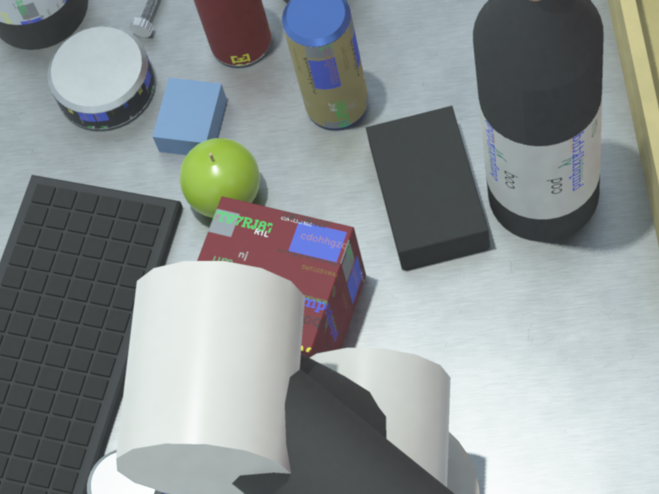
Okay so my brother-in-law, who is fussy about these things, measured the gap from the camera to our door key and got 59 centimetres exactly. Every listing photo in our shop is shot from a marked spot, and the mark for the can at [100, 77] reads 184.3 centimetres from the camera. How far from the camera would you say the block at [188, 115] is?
182.3 centimetres
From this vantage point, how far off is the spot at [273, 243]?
165.8 centimetres
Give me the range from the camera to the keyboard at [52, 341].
174.3 centimetres
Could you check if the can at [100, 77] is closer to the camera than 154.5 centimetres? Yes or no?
no
